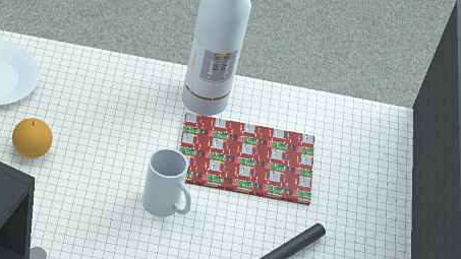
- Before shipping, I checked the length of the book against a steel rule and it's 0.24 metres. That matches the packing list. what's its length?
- 0.24 metres, as you mentioned.
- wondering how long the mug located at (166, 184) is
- 0.12 metres end to end.
